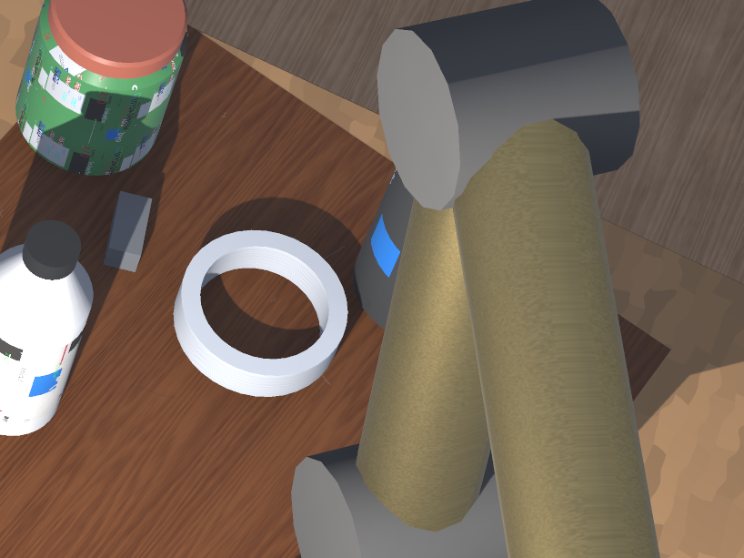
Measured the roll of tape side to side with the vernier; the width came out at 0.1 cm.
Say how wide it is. I think there's been a mix-up: it looks like 0.1 metres, not 0.1 cm.
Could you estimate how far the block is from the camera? Approx. 2.37 metres
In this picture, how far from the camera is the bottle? Approx. 2.21 metres
